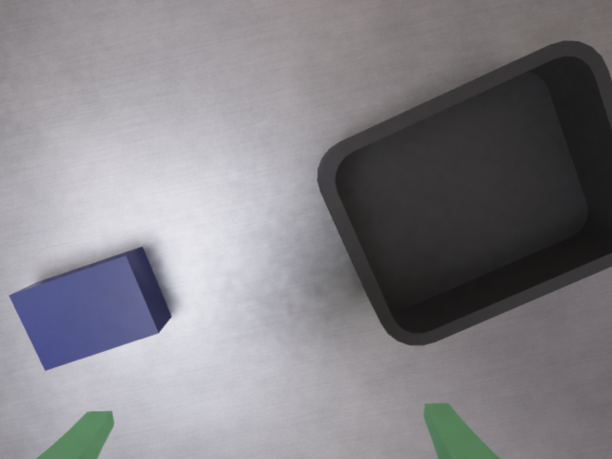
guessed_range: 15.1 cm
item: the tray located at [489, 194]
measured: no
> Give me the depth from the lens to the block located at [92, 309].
approximately 15.5 cm
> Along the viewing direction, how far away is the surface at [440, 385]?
approximately 18.1 cm
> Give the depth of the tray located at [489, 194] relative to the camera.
approximately 16.5 cm
